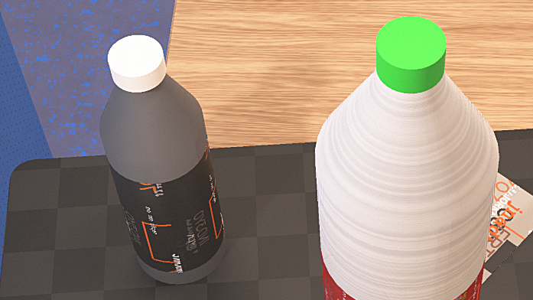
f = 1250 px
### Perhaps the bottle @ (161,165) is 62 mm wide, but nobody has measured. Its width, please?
It's about 59 mm across.

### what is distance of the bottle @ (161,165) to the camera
That's 720 mm.

